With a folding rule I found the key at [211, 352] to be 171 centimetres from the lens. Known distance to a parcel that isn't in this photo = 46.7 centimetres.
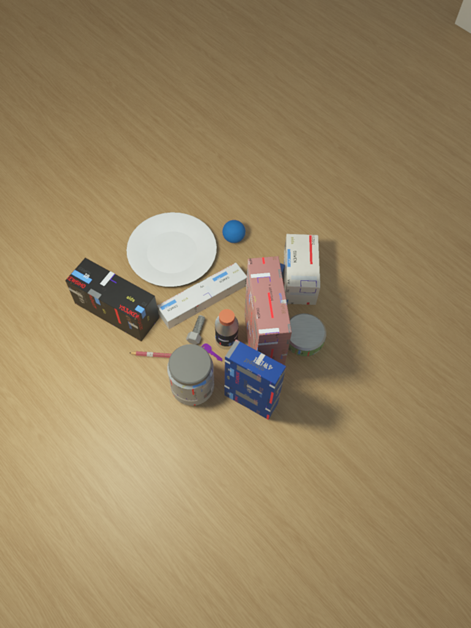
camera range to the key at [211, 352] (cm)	171
